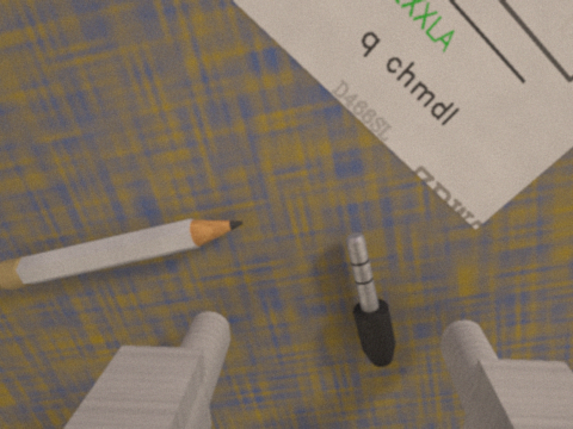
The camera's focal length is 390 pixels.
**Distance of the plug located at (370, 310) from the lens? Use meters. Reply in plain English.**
It's roughly 0.136 meters from the lens.

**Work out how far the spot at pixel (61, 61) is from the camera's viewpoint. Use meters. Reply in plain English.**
It's 0.124 meters away.

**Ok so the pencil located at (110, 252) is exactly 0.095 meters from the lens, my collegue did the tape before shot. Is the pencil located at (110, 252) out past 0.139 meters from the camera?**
No.

